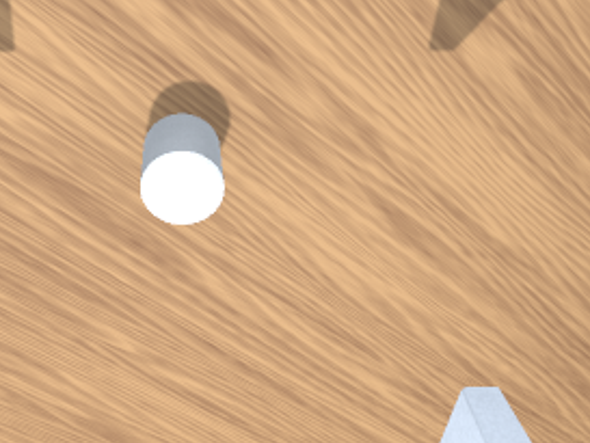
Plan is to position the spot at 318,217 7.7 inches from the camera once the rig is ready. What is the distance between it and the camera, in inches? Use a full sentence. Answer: The distance from the camera to the spot at 318,217 is 9.5 inches.
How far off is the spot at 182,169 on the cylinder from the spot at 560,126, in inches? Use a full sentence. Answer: The Euclidean distance from the spot at 182,169 on the cylinder to the spot at 560,126 measures 5.2 inches.
